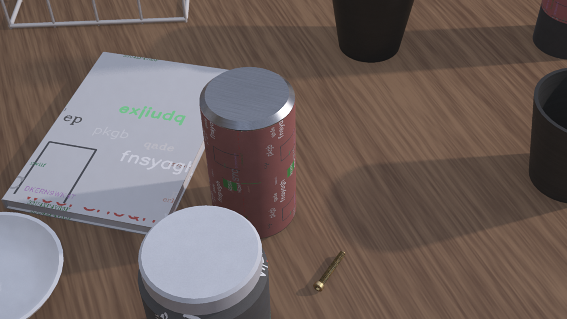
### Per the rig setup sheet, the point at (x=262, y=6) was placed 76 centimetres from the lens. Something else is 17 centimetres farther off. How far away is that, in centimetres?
93

